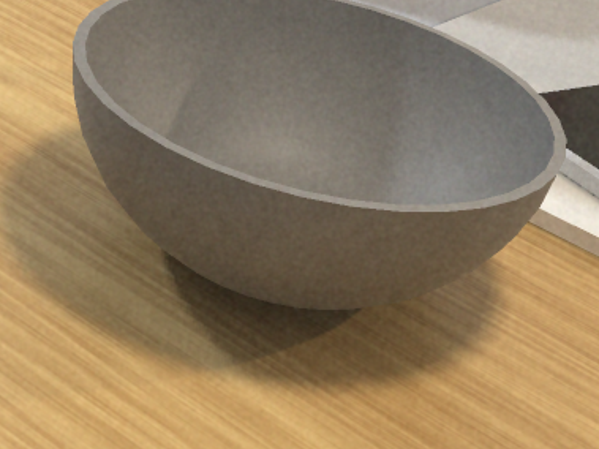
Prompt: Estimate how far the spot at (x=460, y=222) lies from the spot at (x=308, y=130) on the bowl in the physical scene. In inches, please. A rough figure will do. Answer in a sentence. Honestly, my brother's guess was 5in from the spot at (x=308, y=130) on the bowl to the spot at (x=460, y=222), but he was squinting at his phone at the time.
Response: Measured in 3D, the distance from the spot at (x=308, y=130) on the bowl to the spot at (x=460, y=222) is 4in.

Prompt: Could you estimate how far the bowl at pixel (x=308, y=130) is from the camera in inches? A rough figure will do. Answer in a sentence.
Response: The z-distance from the camera to the bowl at pixel (x=308, y=130) is 17in.

